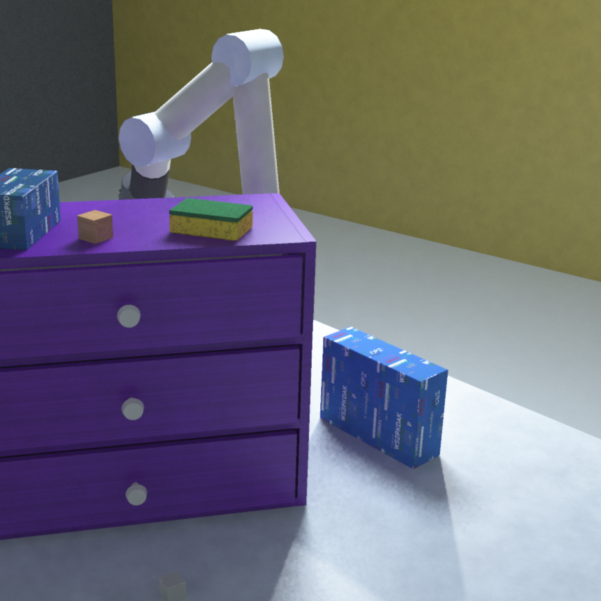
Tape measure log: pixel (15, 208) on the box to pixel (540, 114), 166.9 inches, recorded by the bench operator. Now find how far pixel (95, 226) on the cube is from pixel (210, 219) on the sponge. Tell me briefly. Straight line: 6.4 inches.
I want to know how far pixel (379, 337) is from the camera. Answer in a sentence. It's 175.4 inches away.
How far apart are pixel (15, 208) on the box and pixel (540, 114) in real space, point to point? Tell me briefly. 166.9 inches
